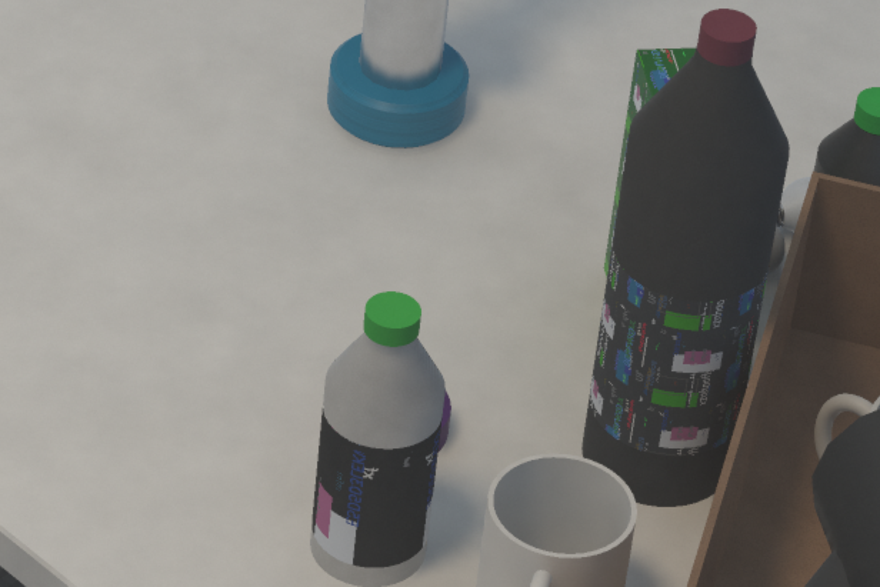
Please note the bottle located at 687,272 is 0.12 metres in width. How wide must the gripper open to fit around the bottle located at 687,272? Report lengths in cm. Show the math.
Actual span = 12.0 cm (as stated)
There's nothing to calculate: the width is 12.0 cm.
